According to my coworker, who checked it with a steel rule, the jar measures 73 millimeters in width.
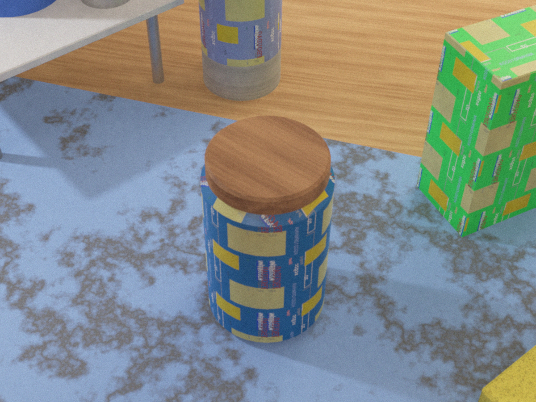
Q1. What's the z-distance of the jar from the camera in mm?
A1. 444 millimetres

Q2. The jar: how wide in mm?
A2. 73 millimetres

